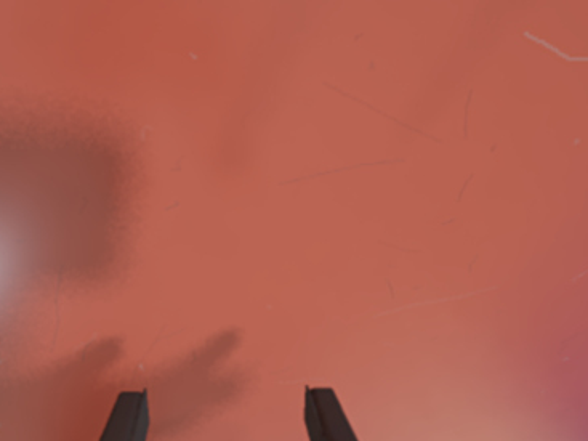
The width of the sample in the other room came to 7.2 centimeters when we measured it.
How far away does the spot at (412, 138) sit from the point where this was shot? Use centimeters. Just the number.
12.6

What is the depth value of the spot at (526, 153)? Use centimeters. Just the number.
14.3

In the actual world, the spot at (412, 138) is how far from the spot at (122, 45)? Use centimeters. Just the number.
8.2

